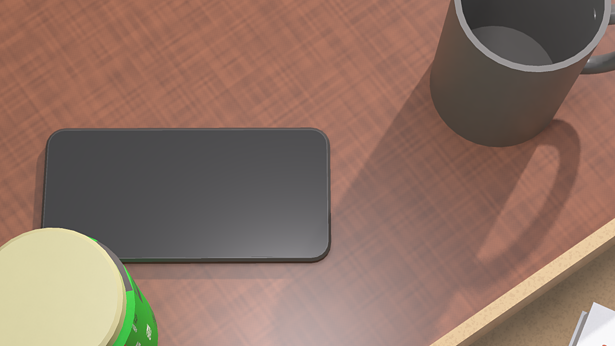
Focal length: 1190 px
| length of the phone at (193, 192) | 0.153 m. |
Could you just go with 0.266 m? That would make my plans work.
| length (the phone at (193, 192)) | 0.153 m. |
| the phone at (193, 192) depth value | 0.635 m. |
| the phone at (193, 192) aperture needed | 0.074 m. |
